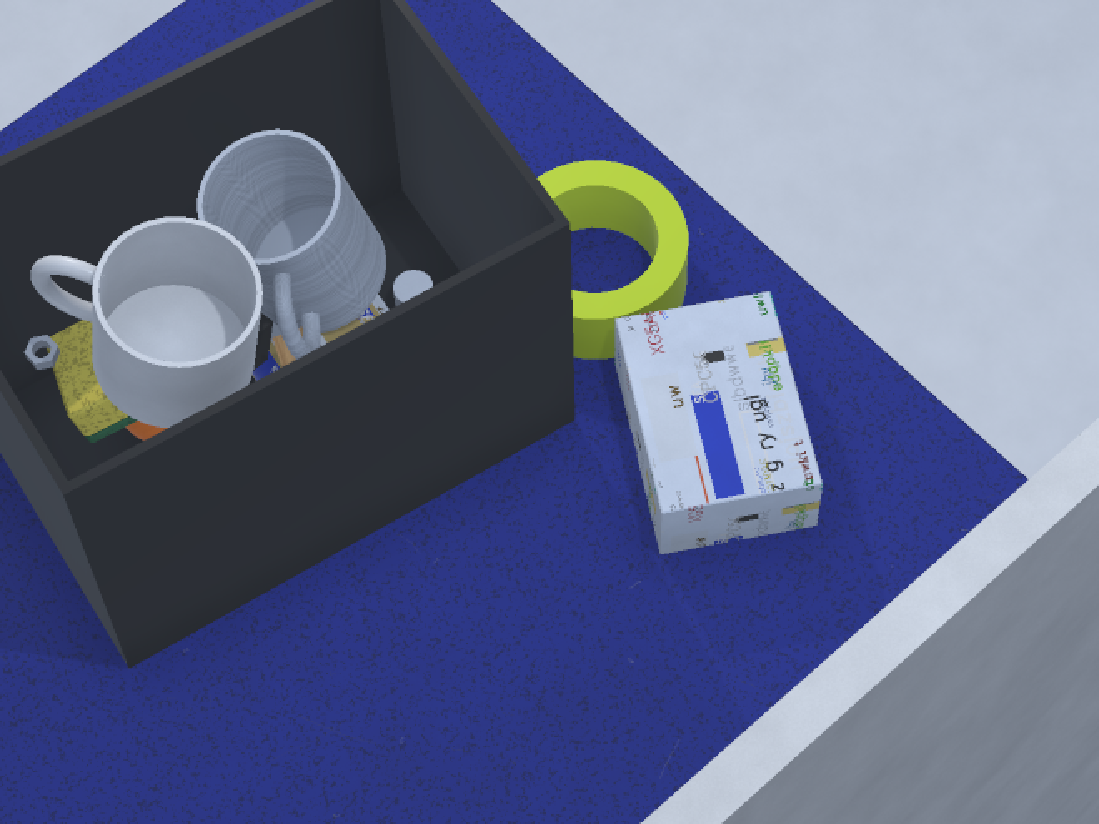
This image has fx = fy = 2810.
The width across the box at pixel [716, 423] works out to 0.1 m.
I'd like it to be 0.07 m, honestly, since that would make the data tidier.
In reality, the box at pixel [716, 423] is 0.1 m wide.
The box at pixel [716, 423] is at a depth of 1.61 m.
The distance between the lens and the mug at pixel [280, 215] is 1.62 m.
